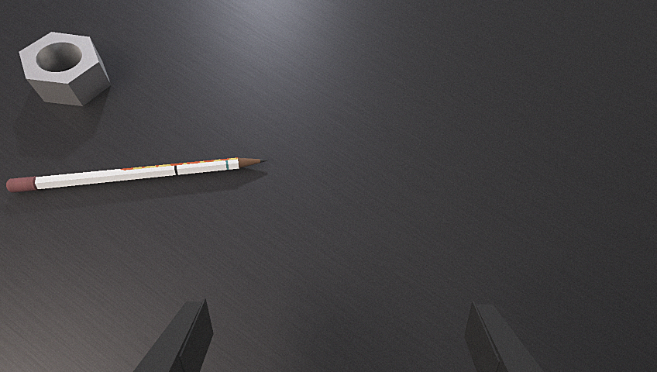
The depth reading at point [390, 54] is 29.3 centimetres.
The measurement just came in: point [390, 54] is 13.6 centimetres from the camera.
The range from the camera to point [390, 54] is 13.6 centimetres.
